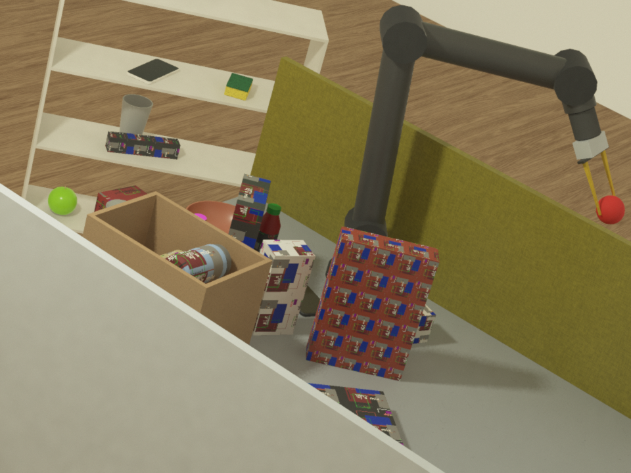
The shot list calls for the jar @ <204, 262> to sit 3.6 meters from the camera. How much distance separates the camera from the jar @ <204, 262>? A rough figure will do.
~3.1 meters
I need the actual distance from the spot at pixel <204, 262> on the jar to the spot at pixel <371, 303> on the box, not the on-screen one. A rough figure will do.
~0.4 meters
